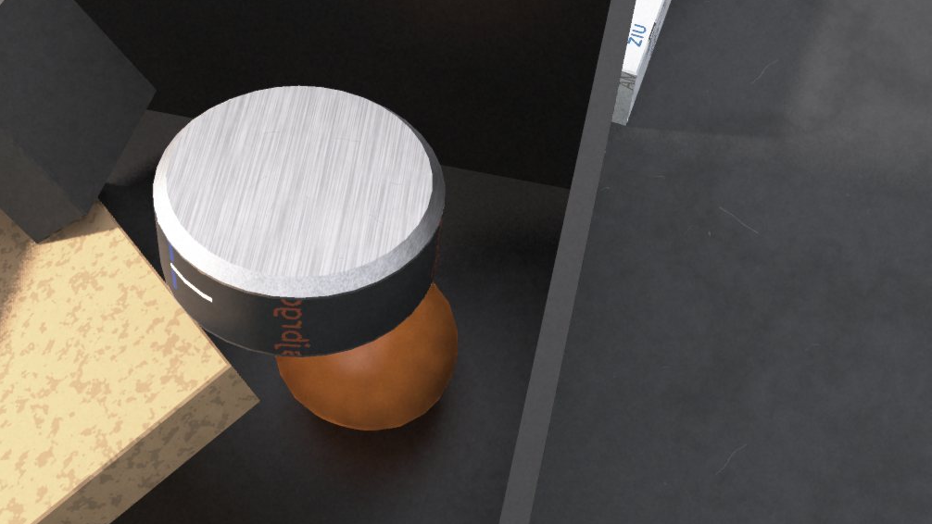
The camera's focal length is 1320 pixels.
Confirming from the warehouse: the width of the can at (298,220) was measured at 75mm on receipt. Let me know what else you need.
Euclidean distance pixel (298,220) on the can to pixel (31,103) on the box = 98mm
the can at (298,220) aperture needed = 75mm
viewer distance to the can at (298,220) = 343mm
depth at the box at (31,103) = 388mm
